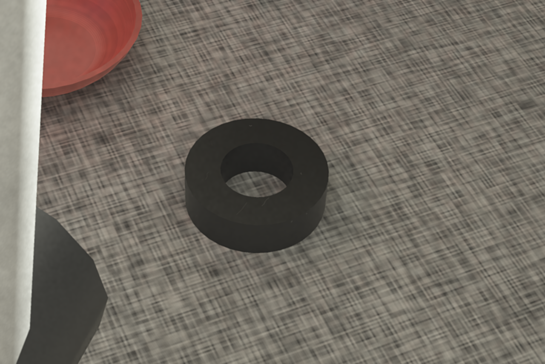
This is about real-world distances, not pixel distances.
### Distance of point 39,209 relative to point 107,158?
20 centimetres

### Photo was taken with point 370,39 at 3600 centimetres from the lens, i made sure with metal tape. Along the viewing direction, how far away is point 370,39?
That 3600 centimetres doesn't fit this picture. I'd estimate 59.9 centimetres.

